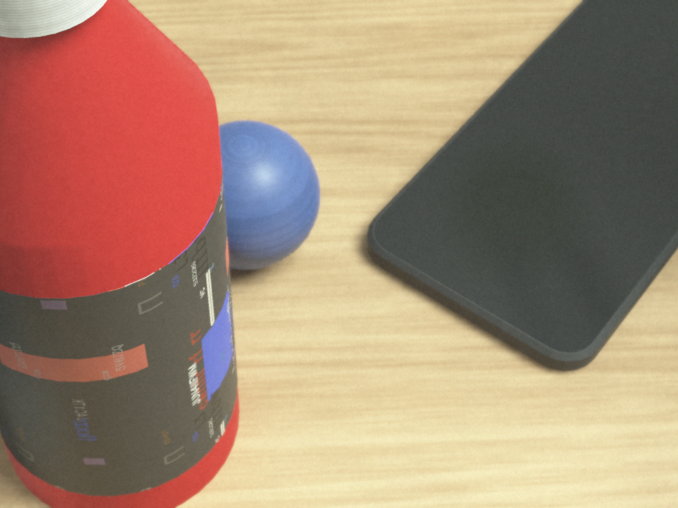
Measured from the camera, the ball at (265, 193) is 14 in away.
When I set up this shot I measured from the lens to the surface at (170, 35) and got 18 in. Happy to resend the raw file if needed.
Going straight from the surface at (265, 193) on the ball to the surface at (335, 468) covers 3.1 in.
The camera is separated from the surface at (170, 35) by 18 in.
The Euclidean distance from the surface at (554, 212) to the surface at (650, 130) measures 1.9 in.
